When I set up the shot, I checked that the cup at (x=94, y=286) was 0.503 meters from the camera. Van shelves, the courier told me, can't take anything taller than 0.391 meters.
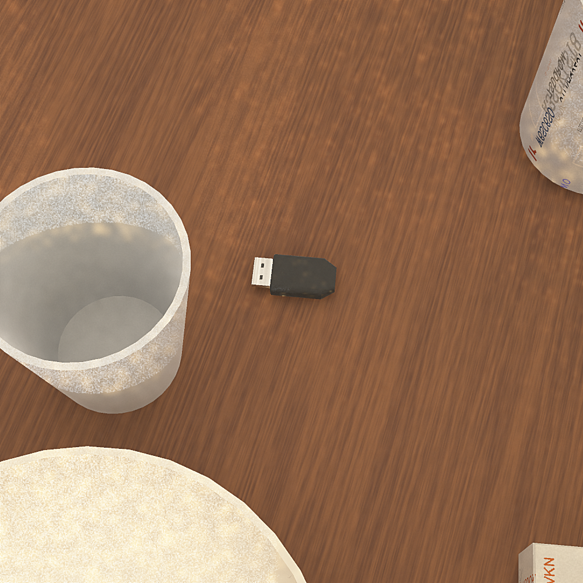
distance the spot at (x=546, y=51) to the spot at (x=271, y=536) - 0.275 meters.
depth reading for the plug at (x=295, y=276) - 0.513 meters.
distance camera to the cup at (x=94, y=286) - 0.503 meters.
